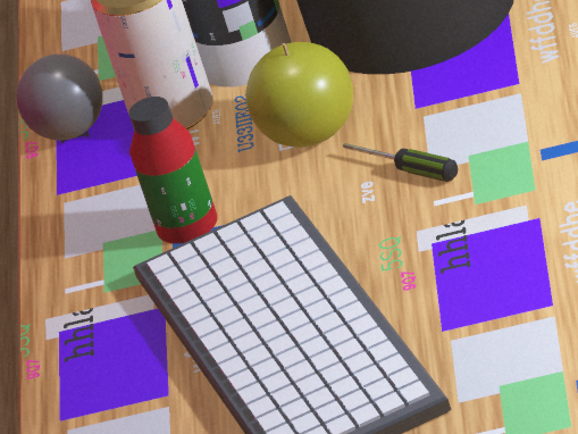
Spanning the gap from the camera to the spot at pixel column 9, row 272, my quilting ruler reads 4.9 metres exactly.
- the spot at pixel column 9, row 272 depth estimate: 4.9 metres.
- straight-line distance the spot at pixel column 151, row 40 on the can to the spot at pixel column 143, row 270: 0.2 metres.
